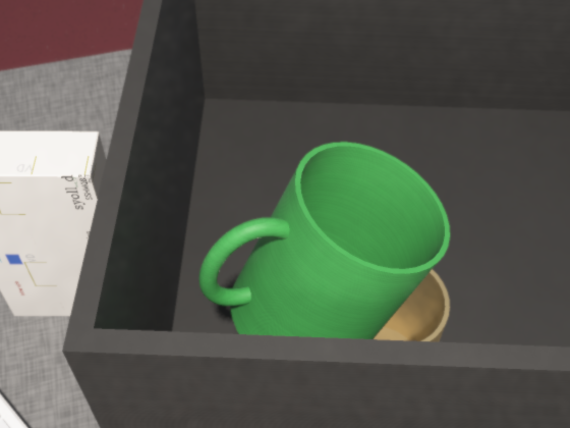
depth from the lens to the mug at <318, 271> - 0.39 meters.
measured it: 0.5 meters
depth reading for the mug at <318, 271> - 0.5 meters.
